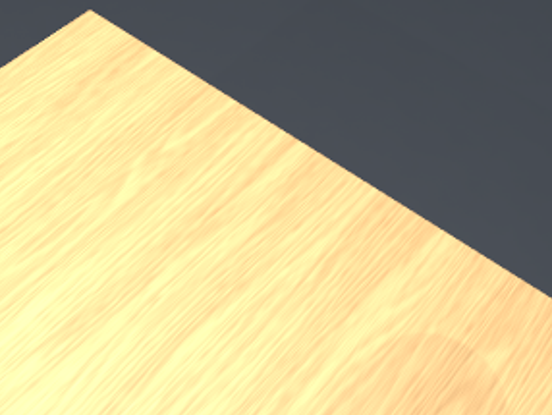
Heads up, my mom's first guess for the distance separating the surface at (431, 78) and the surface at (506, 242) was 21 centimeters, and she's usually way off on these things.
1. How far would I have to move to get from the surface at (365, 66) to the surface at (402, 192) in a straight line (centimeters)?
Straight line: 36.2 centimeters.
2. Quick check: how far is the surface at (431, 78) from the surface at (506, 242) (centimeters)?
It's about 45.5 centimeters.
